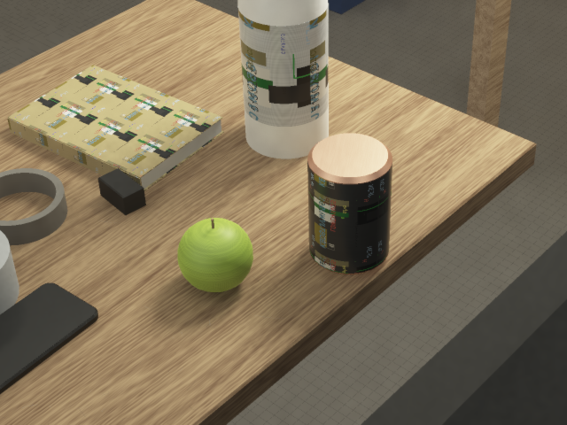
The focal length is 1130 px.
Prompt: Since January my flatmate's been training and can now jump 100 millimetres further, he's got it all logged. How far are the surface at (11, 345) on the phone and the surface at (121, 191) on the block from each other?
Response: approx 205 millimetres

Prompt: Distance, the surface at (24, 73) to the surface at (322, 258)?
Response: Somewhere around 492 millimetres.

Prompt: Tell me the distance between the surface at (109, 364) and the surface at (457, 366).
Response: They're about 600 millimetres apart.

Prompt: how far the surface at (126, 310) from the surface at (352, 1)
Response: Roughly 2405 millimetres in a straight line.

